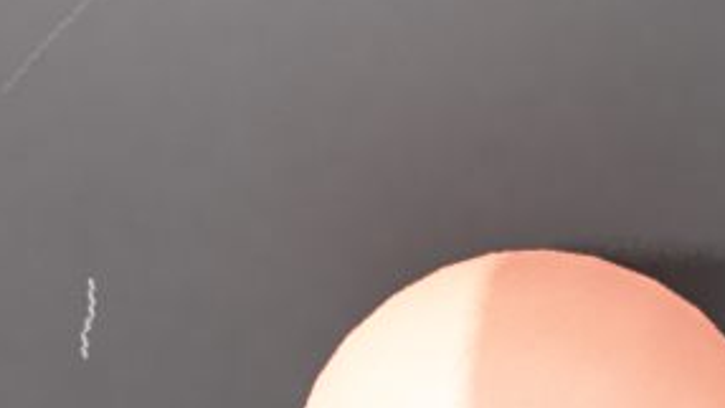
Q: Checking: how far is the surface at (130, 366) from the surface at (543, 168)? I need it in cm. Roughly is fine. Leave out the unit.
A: 6
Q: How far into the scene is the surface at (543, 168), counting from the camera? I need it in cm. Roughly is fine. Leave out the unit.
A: 16
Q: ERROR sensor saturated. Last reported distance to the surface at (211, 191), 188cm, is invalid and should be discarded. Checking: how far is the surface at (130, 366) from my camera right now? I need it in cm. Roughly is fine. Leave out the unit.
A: 17
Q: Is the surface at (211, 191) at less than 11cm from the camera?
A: no
